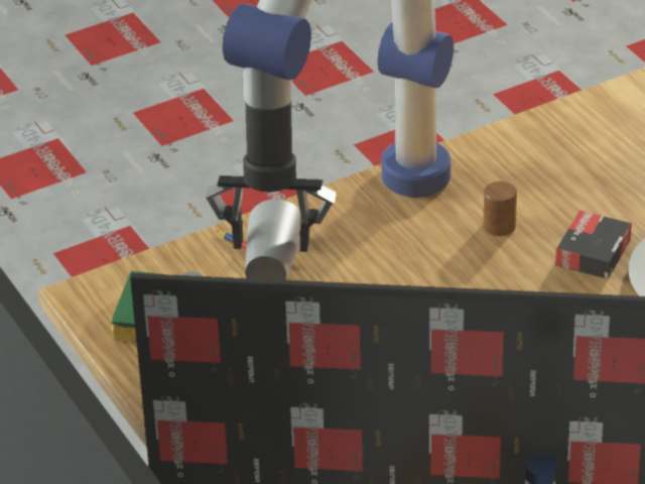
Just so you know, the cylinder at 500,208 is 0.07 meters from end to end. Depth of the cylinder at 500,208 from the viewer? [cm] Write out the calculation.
True size = 7.0 cm (as stated)
Edge pixels: (499, 235), (501, 182)
Size in pixels = sqrt((501 - 499)^2 + (235 - 182)^2) = 53 px
Focal length ≈ 2470 px
Distance from the camera = focal length * true size / size in pixels = 2470 * 7.0 / 53 = 326.2 cm
